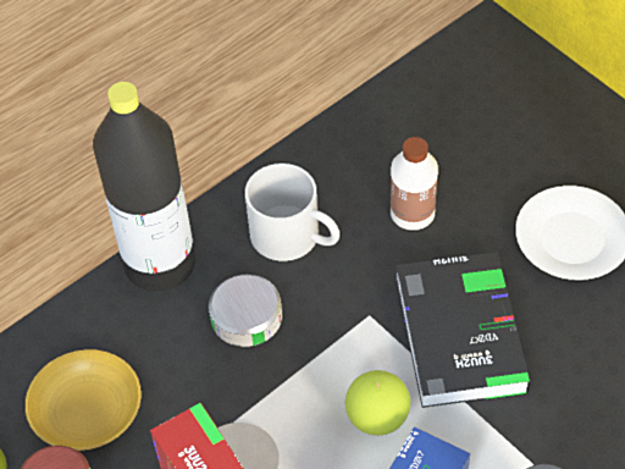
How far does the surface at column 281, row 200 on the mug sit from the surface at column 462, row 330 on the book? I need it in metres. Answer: 0.3 m
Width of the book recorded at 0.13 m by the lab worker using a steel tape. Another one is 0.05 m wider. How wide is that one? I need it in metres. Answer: 0.18 m
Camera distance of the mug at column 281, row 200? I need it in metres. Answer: 1.79 m
